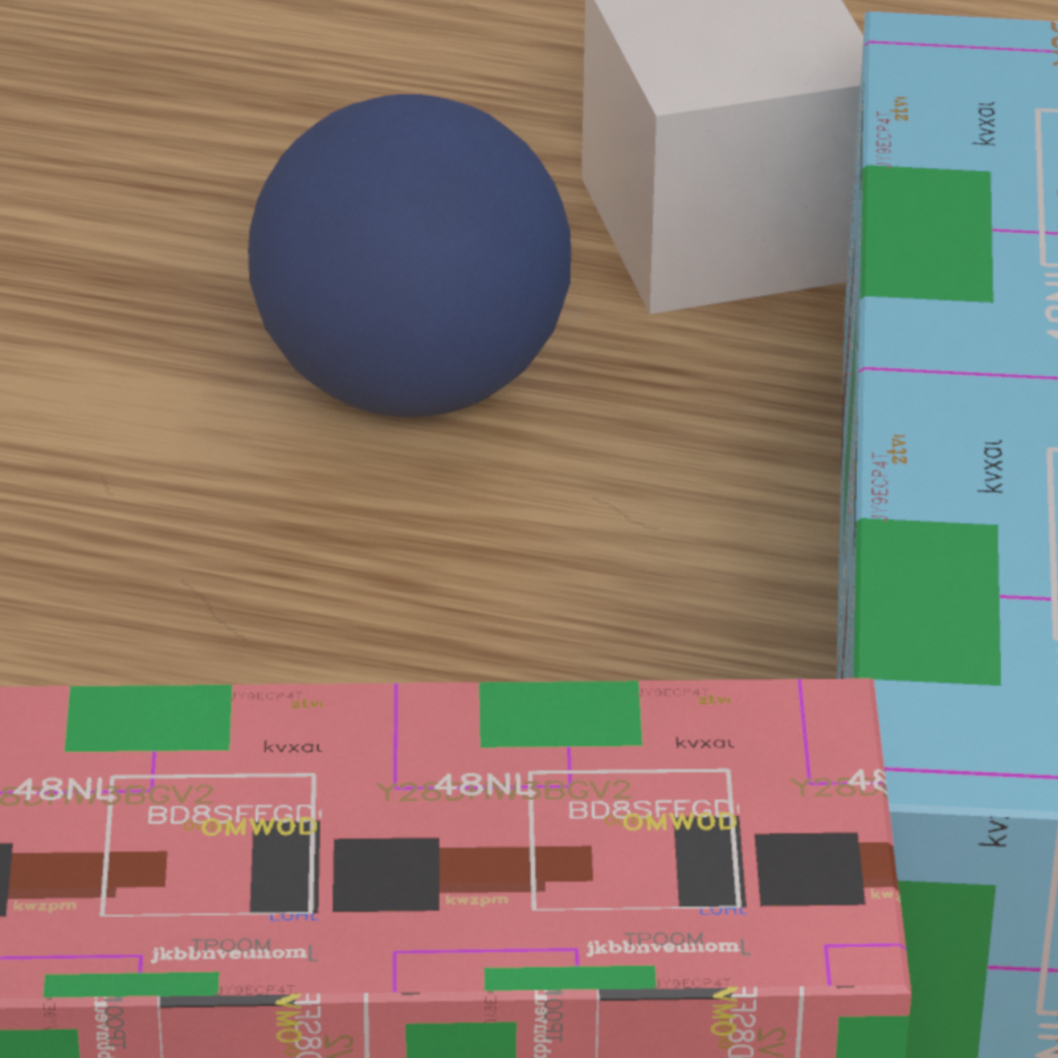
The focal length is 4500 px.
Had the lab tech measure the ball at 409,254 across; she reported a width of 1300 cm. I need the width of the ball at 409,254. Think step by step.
1300 cm can't be right, so I'll go by the picture.
Depth ≈ 78.0 cm
Endpoints: (248, 255), (570, 255)
Size in pixels = 570 − 248 = 322 px
Physical size = depth × size in pixels / focal length = 78.0 × 322 / 4500 = 5.6 cm
